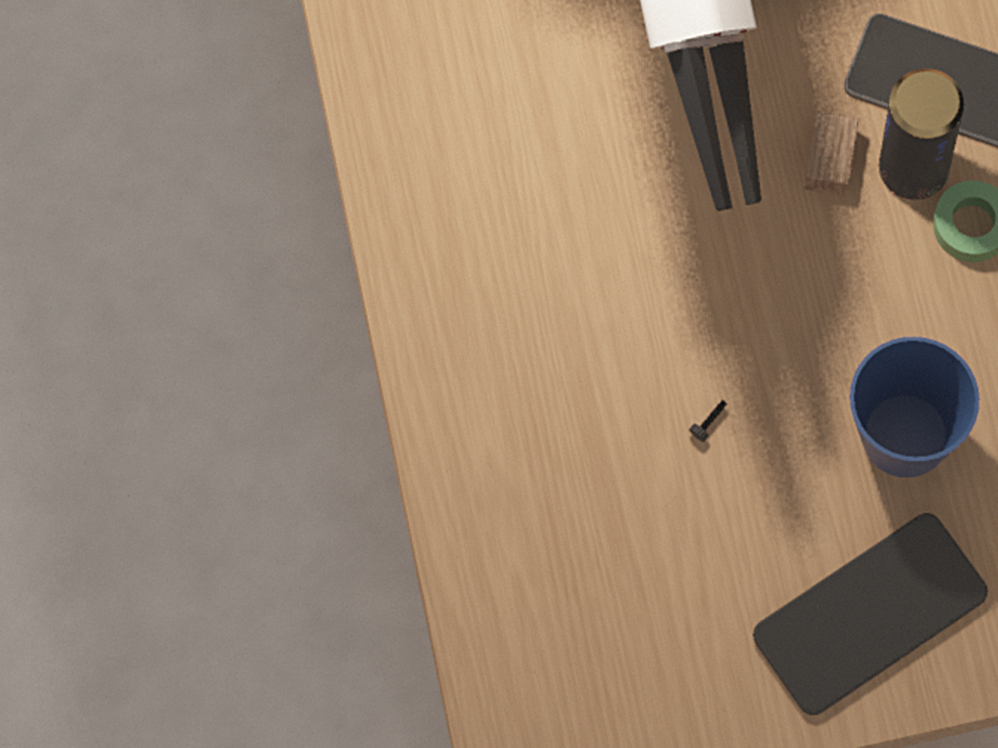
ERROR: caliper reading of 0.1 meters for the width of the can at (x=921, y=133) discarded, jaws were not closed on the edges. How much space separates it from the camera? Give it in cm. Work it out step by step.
Physical size: about 5.1 cm
Endpoints: (885, 128), (956, 140)
Size in pixels = sqrt((956 - 885)^2 + (140 - 128)^2) = 72 px
Focal length: about 3170 px
Distance = focal length * physical size / size in pixels = 3170 * 5.1 / 72 = 224.5 cm
